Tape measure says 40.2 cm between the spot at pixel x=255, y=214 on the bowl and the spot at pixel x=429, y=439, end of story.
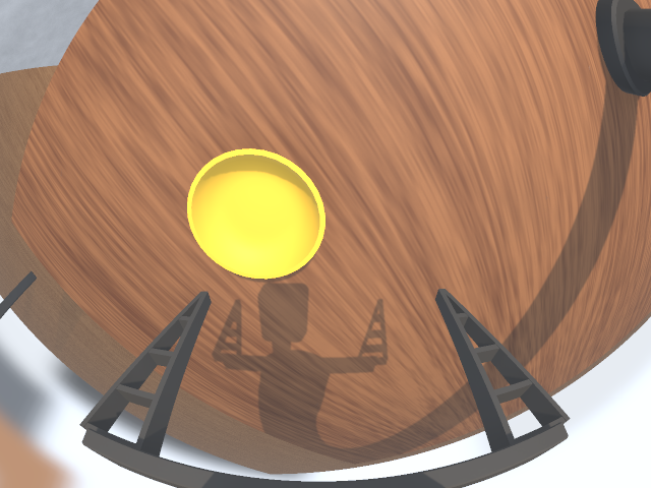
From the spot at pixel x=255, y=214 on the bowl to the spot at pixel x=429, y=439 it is 40.2 cm.
